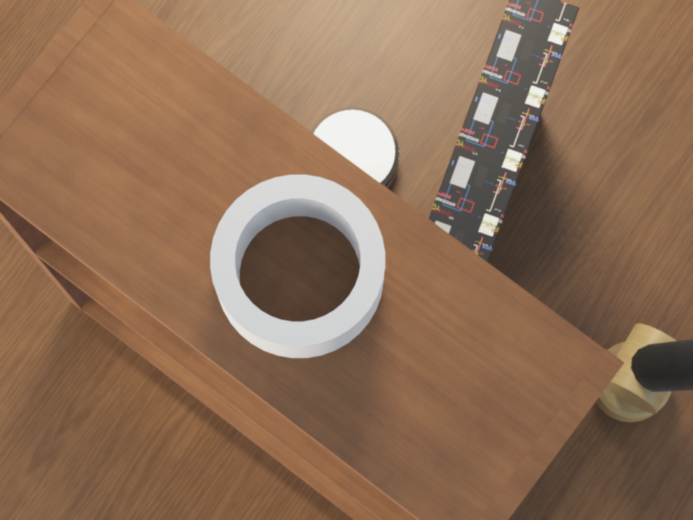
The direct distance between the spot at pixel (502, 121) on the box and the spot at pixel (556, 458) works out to 37 cm.
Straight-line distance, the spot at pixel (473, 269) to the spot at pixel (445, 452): 12 cm.
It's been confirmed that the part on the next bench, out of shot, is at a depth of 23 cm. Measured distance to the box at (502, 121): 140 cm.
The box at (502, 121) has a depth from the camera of 140 cm.
